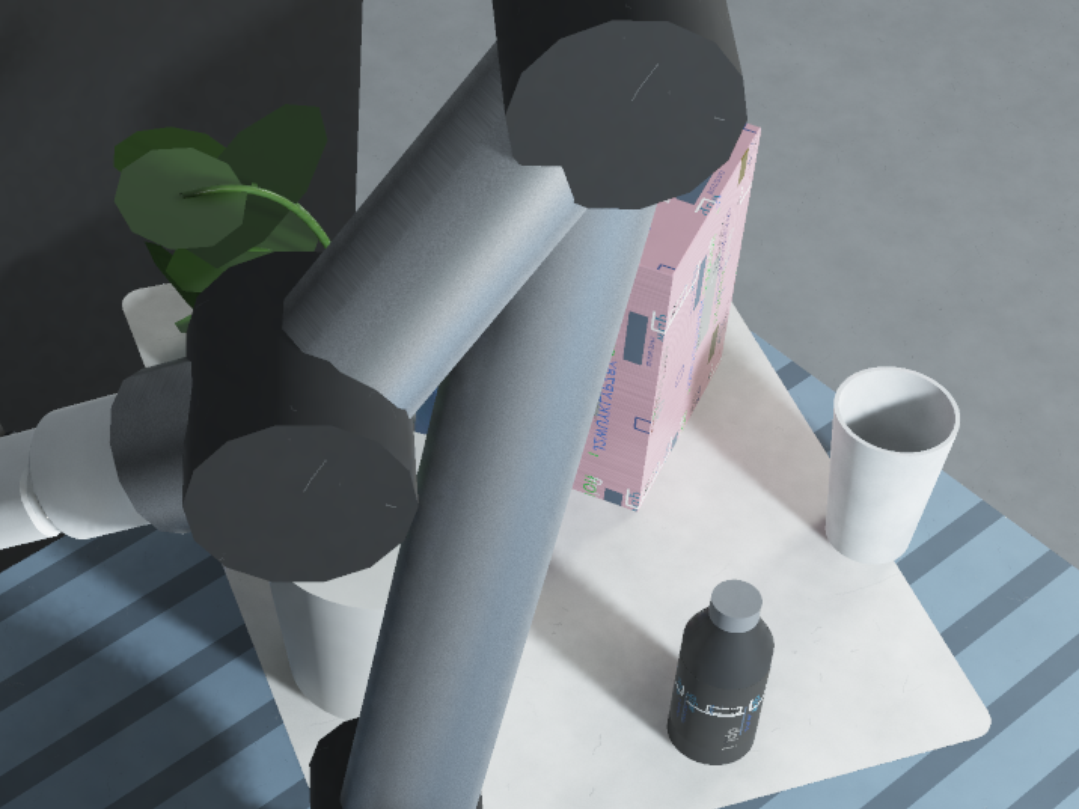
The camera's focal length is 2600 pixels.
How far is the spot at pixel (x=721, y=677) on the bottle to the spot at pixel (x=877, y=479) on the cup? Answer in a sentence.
The distance is about 0.2 m.
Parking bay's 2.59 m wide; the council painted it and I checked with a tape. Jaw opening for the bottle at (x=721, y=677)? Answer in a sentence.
It's about 0.05 m across.
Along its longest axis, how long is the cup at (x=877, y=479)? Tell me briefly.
Around 0.13 m long.
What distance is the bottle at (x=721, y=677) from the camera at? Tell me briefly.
Close to 1.52 m.
